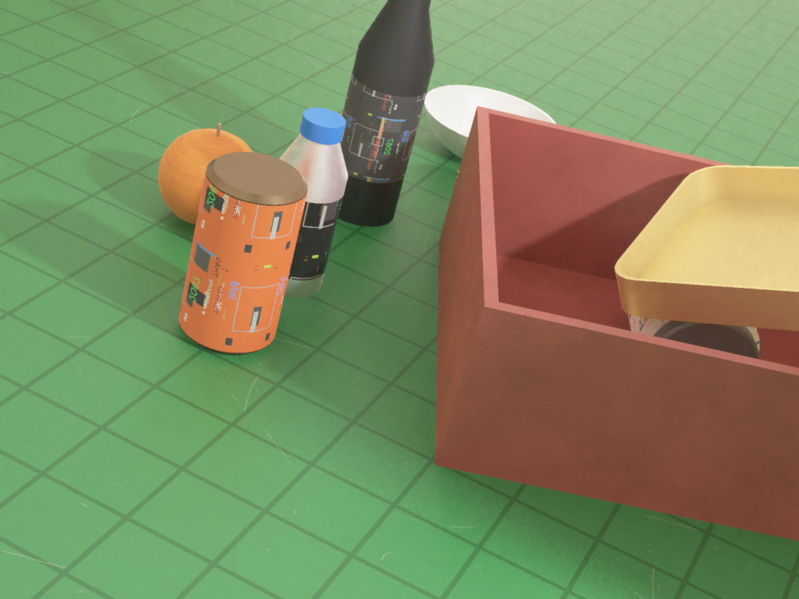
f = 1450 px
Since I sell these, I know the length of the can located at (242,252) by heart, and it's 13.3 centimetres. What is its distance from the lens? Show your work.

Physical size ≈ 13.3 cm (given)
Endpoints: (224, 353), (261, 154)
Size in pixels = √((261 - 224)² + (353 - 154)²) = 202 px
Depth = focal length × physical size / size in pixels = 1450 × 13.3 / 202 = 95.5 cm
